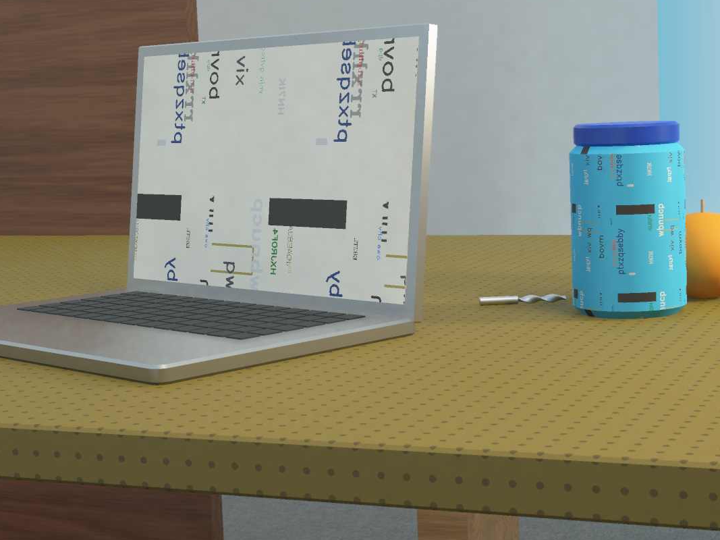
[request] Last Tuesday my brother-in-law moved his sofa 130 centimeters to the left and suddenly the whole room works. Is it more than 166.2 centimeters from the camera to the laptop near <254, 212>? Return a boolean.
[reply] false
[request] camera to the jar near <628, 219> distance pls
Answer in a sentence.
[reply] The camera is 106 centimeters from the jar near <628, 219>.
